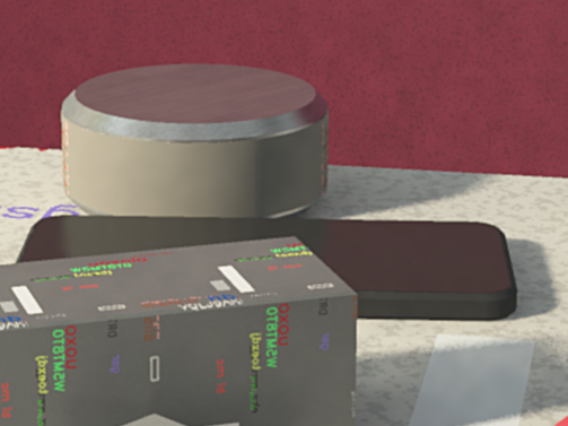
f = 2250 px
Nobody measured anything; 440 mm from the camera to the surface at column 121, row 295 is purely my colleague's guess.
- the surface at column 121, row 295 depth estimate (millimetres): 519
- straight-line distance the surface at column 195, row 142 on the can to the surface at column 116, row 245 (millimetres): 45
